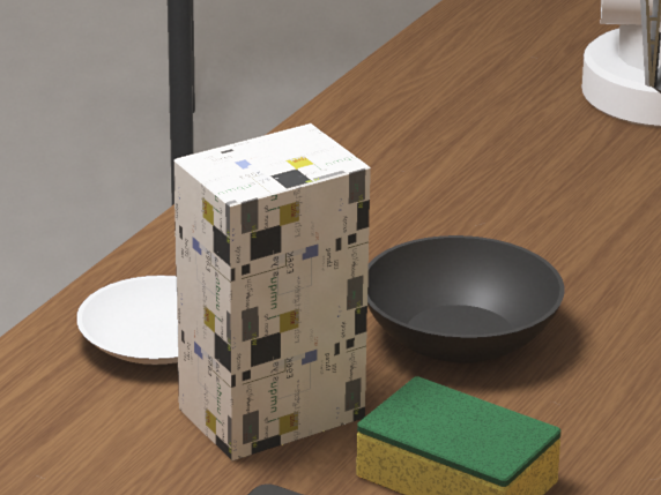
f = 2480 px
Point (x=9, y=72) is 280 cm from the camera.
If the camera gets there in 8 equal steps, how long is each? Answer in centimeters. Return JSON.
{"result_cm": 35}
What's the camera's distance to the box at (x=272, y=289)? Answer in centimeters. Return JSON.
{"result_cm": 115}
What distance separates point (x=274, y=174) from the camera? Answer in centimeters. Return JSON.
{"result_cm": 115}
